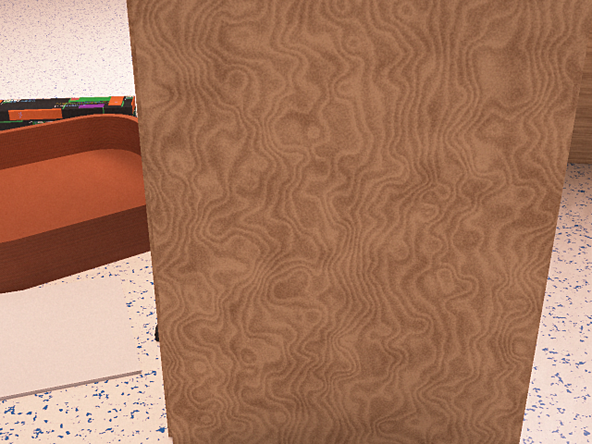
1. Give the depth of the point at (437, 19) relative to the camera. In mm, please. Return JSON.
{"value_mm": 244}
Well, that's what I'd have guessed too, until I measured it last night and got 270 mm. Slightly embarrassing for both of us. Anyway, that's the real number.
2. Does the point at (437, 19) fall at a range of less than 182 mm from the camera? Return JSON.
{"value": false}
